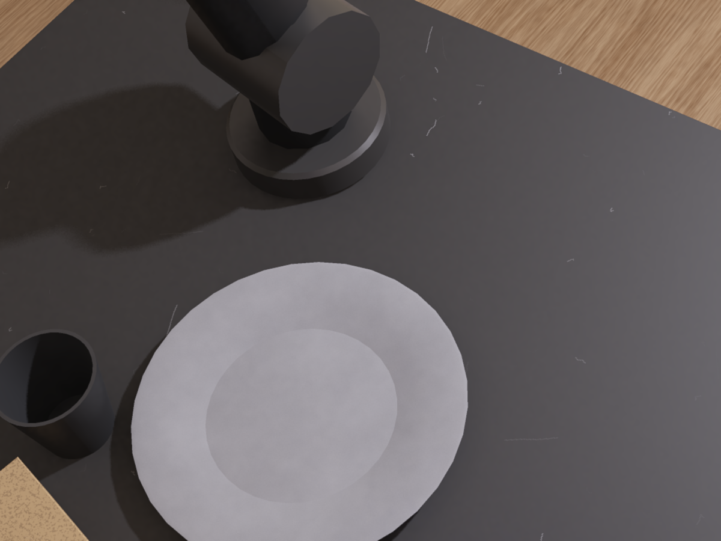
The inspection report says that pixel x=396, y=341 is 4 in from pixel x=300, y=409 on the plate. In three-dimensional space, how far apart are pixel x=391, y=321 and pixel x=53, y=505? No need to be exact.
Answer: From pixel x=391, y=321 to pixel x=53, y=505 it is 13 in.
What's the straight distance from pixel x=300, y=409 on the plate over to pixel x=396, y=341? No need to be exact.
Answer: Measured point to point, pixel x=300, y=409 on the plate and pixel x=396, y=341 are 4 in apart.
